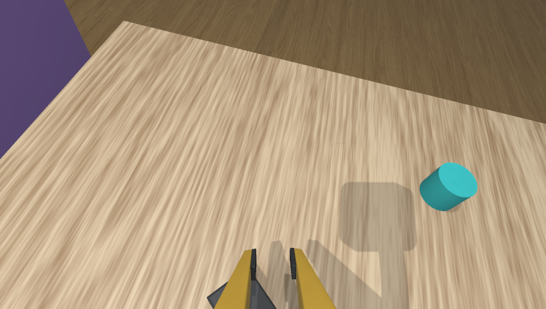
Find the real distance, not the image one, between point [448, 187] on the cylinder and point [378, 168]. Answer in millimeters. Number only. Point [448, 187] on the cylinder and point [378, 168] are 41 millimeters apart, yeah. 41
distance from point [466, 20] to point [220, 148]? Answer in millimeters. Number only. 1860
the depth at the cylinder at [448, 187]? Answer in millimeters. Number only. 165
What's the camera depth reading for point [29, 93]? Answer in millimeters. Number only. 237
